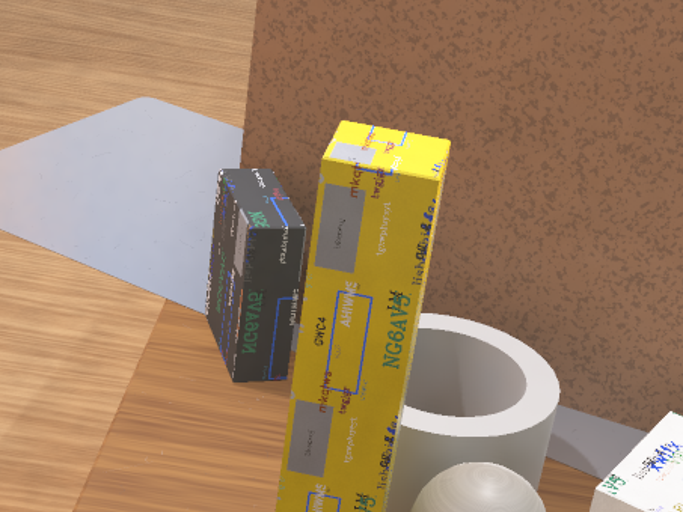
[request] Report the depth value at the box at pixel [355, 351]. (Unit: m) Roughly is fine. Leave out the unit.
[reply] 0.52
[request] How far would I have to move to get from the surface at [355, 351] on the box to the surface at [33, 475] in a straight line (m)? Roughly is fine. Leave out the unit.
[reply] 1.26
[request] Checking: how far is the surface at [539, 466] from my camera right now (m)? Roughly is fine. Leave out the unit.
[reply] 0.63
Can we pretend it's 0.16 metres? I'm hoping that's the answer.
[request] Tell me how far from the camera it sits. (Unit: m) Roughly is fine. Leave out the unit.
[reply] 0.63
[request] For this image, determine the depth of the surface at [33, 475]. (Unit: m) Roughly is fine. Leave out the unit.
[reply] 1.7
